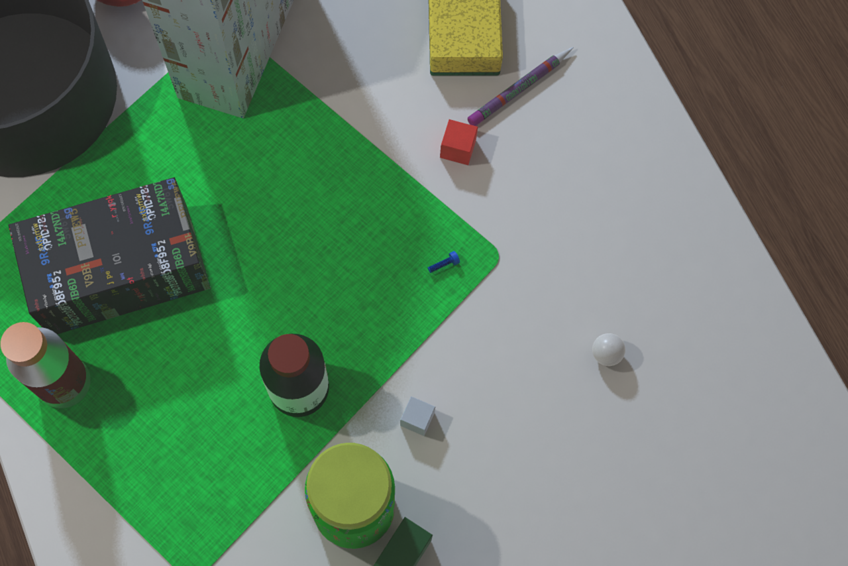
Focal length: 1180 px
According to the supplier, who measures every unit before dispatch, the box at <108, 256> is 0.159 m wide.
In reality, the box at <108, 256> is 0.159 m wide.
